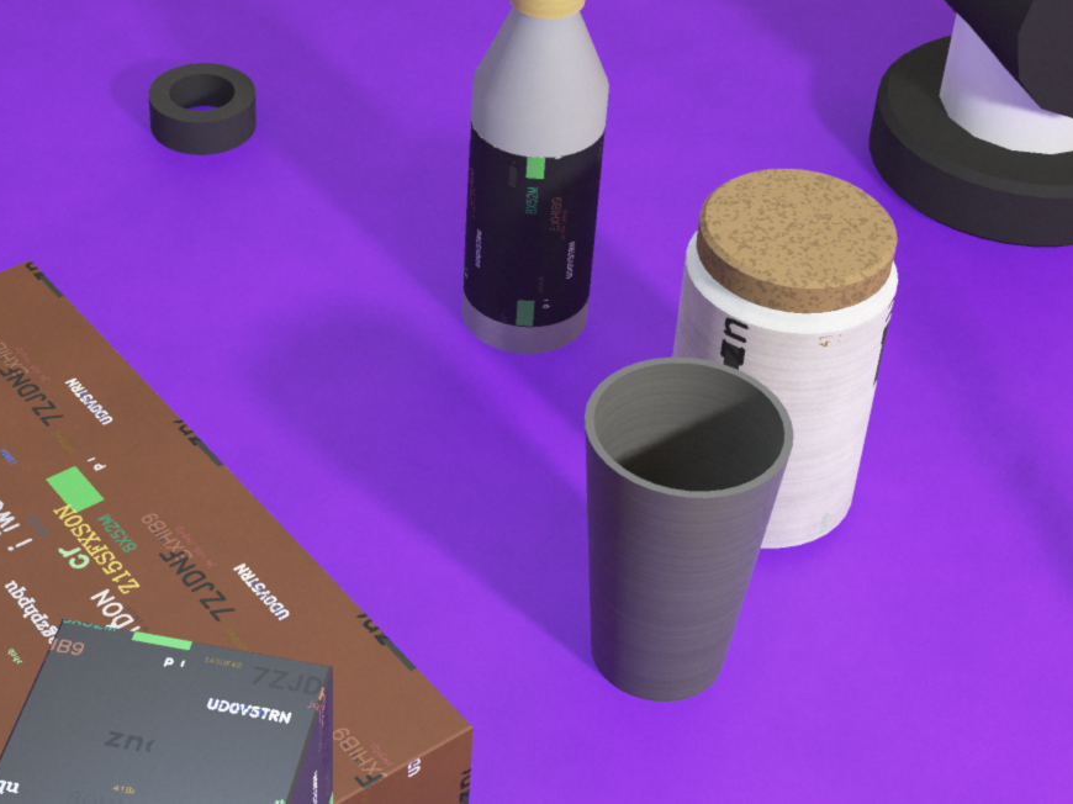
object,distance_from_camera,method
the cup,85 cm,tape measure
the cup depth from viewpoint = 85 cm
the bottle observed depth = 103 cm
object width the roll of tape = 6 cm
